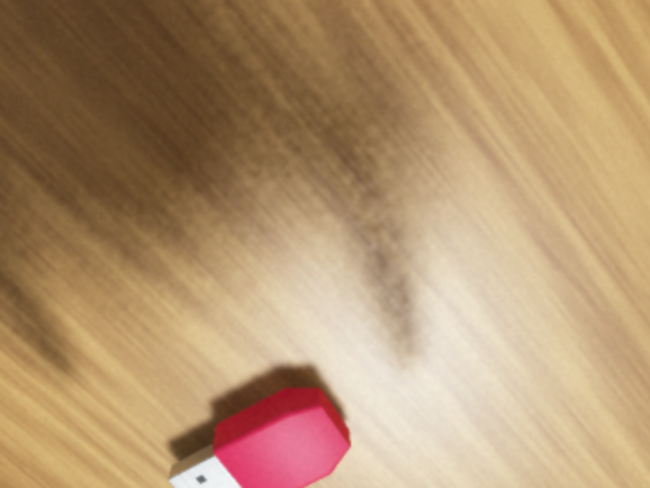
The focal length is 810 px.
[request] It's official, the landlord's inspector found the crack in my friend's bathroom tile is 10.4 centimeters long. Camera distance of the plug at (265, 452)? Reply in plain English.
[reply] The distance from the camera to the plug at (265, 452) is 15 centimeters.
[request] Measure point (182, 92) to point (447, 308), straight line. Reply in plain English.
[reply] The direct distance between point (182, 92) and point (447, 308) works out to 6.1 centimeters.
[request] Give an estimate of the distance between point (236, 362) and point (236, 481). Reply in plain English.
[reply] A straight line from point (236, 362) to point (236, 481) would be 2.3 centimeters long.
